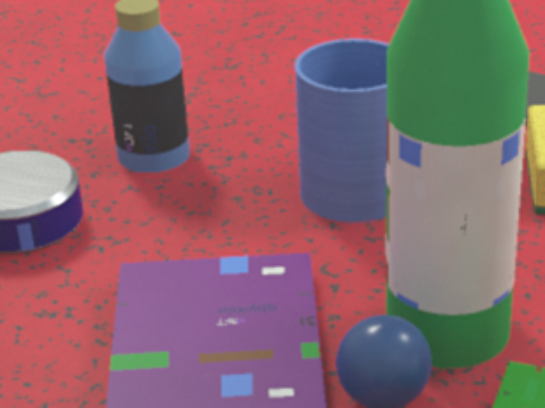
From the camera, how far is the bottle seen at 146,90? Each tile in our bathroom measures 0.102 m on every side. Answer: About 0.953 m from the camera.
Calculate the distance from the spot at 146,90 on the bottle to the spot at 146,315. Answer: Roughly 0.204 m.
